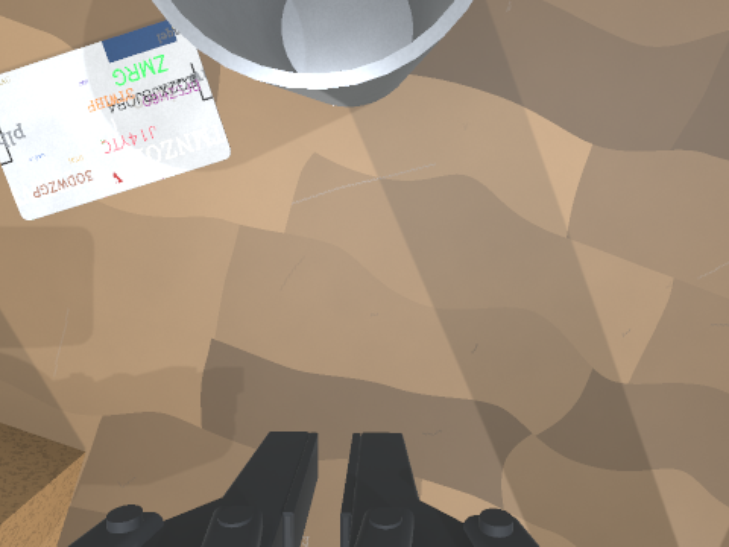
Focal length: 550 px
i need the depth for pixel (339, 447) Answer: It's 230 millimeters away.
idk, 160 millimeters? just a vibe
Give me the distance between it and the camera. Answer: Roughly 230 millimeters.
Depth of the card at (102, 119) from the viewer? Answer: About 214 millimeters.
